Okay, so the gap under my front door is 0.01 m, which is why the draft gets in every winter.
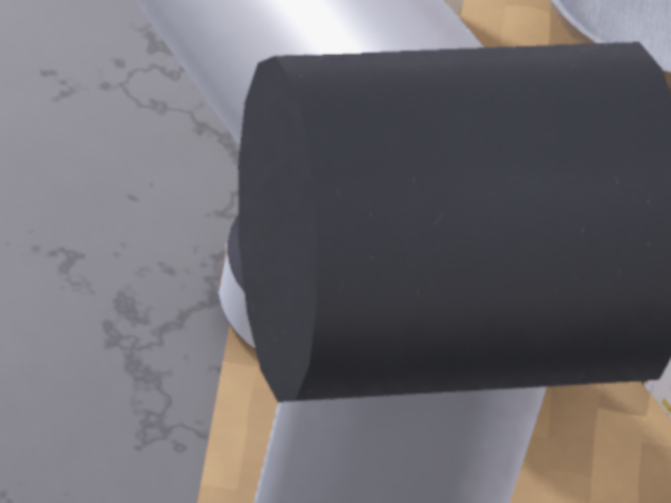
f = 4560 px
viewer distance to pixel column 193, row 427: 1.9 m
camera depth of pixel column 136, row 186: 2 m
